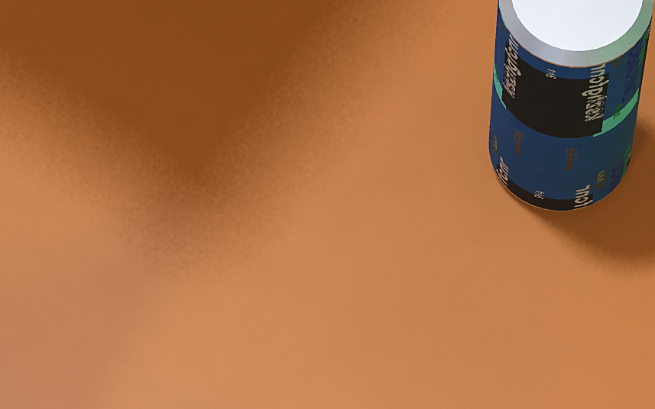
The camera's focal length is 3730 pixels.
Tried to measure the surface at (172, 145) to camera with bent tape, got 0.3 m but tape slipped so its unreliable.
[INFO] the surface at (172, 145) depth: 1.4 m
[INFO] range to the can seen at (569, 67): 1.3 m
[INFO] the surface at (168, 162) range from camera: 1.4 m
